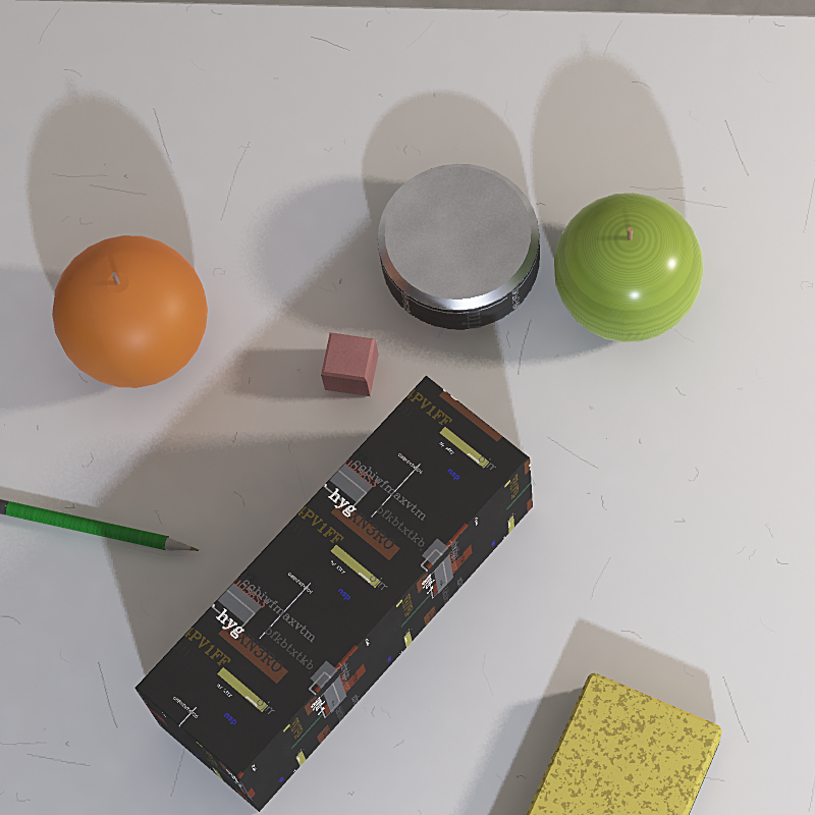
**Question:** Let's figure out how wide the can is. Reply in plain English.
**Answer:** My estimate is 84 mm.

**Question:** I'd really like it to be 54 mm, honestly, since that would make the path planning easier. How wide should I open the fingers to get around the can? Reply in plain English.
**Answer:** Somewhere near 84 mm.

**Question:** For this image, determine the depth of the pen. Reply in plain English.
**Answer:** 1253 mm or so.

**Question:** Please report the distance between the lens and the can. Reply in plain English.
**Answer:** Around 1280 mm.

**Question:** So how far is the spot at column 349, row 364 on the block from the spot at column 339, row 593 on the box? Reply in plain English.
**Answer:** Roughly 149 mm in a straight line.

